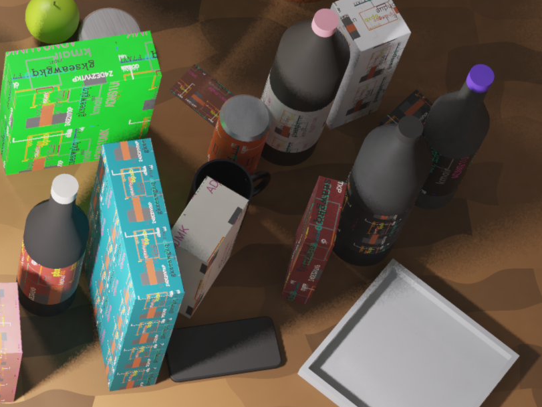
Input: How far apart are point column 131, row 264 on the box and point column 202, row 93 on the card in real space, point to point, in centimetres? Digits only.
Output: 49
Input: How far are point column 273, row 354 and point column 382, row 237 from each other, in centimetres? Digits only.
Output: 20
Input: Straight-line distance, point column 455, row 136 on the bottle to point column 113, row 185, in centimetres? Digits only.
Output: 46
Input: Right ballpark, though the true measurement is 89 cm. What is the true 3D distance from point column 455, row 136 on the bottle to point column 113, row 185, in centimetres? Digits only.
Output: 89
